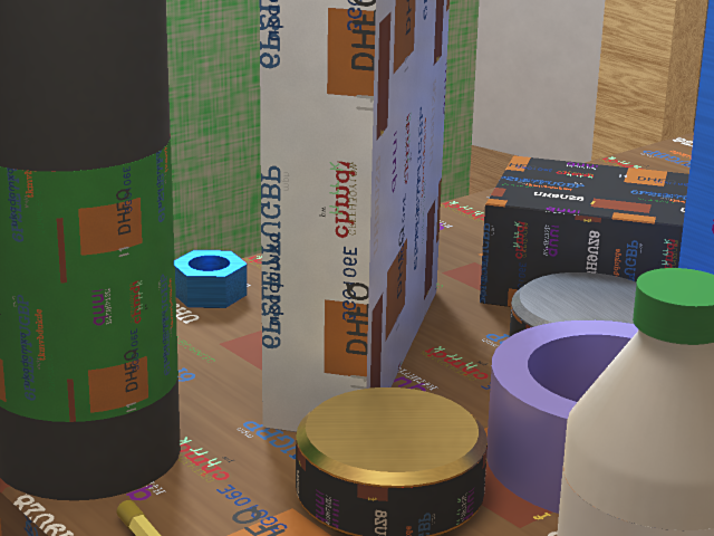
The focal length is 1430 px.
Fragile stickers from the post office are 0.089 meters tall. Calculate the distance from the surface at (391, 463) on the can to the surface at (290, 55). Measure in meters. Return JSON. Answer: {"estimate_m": 0.183}
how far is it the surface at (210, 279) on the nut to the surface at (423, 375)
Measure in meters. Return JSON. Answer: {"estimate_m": 0.146}
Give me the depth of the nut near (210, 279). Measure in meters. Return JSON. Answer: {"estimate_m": 0.828}
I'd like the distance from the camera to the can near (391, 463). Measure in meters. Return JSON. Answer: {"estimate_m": 0.607}
